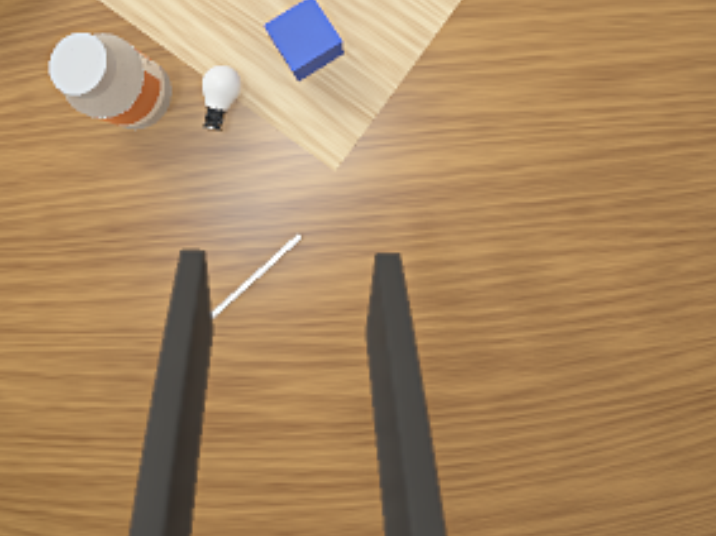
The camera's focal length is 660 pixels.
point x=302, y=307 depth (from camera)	373 mm
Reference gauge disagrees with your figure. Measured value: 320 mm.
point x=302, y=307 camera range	320 mm
